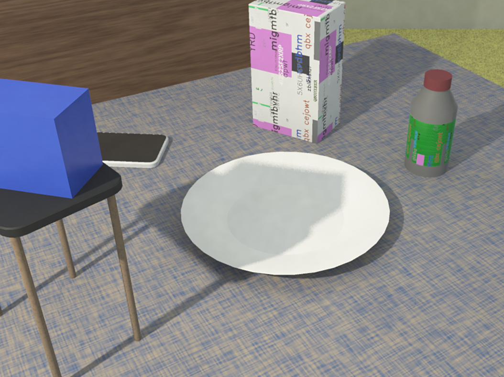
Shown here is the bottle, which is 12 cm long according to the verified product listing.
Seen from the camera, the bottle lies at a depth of 69.3 cm.
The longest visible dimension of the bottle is 12 cm.
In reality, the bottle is 4.8 cm wide.
